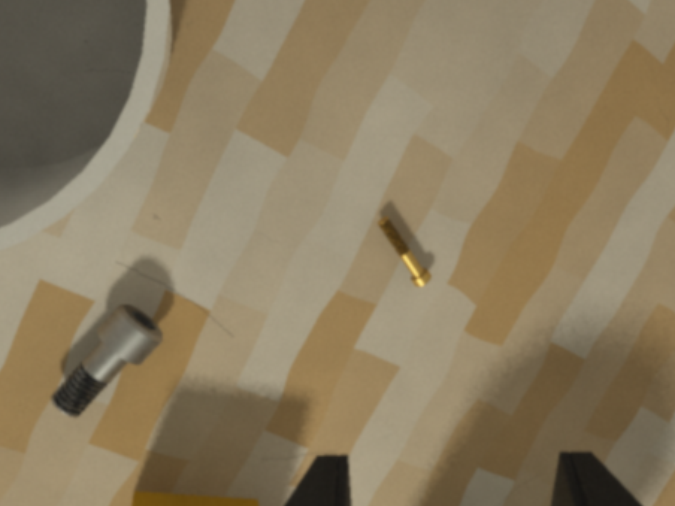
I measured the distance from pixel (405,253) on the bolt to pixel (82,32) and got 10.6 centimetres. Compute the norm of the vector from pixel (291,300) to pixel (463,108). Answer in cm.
7.8

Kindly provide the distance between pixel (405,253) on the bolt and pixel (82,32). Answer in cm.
10.6

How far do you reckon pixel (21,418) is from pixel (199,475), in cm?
5.5

